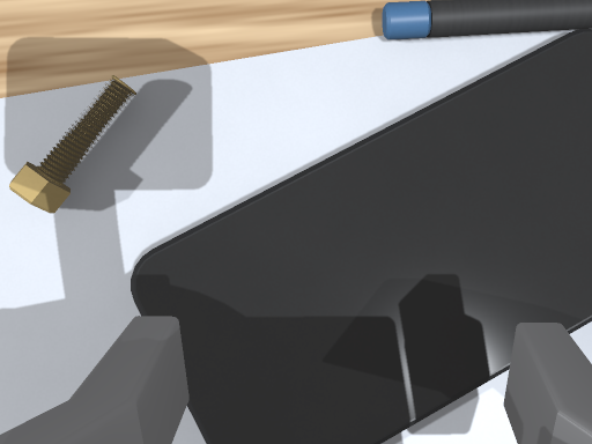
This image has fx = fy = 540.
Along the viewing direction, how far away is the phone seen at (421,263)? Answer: It's roughly 0.142 metres from the lens.
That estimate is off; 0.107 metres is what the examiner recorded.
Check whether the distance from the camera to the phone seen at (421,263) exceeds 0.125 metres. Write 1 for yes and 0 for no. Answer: 0
